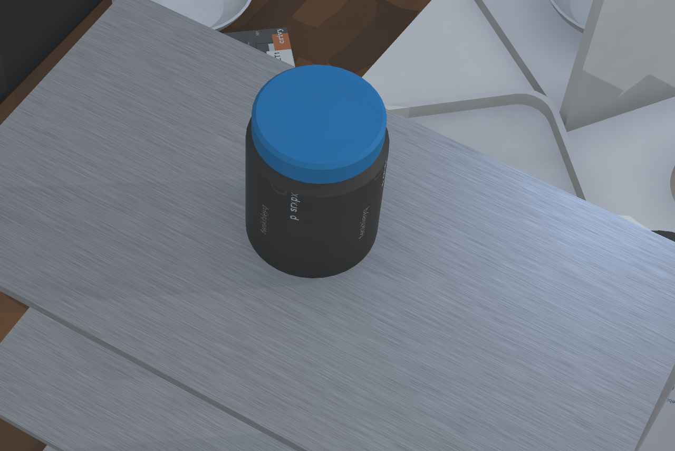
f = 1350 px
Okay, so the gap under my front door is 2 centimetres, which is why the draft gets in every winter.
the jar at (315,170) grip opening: 7 centimetres
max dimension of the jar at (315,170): 11 centimetres
